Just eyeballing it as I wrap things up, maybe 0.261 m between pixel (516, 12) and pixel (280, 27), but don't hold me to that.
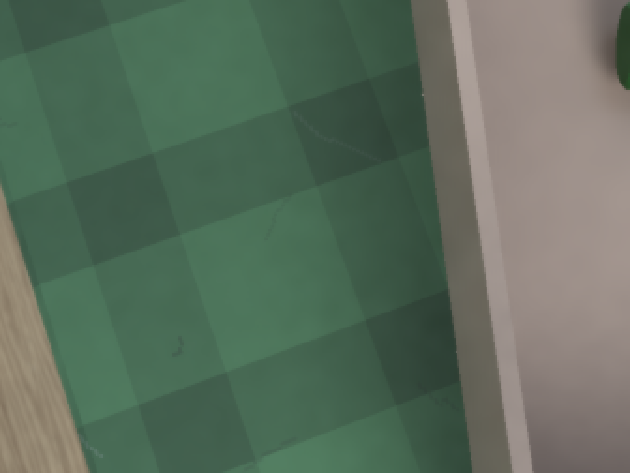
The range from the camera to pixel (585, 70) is 0.238 m.
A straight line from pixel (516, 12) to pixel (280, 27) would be 0.051 m long.
